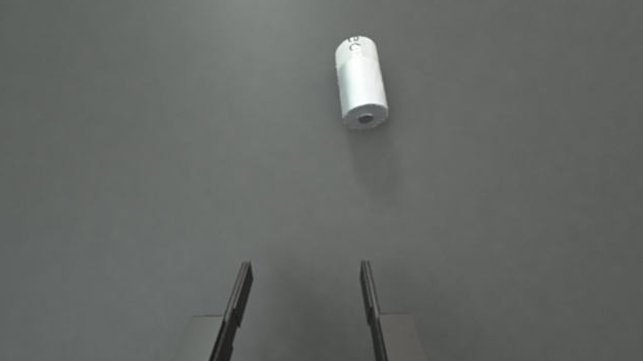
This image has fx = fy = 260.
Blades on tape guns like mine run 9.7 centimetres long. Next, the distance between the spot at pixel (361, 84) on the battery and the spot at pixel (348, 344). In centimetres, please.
roughly 16.5 centimetres
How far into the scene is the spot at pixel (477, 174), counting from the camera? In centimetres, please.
roughly 19.4 centimetres
